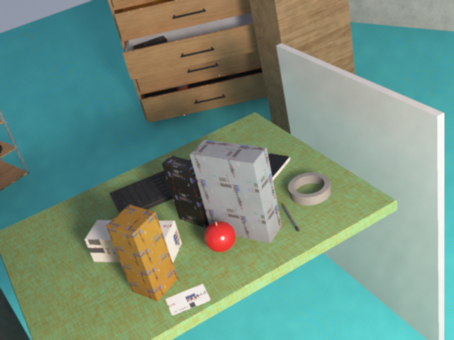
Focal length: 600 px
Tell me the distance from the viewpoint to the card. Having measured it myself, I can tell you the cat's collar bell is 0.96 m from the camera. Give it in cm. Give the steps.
Real size ≈ 8.5 cm
Opposite edges: (168, 307), (206, 291)
Apparent size = √((206 - 168)² + (307 - 291)²) = 41 px
Distance = focal length · real size / apparent size = 600 · 8.5 / 41 = 124.4 cm
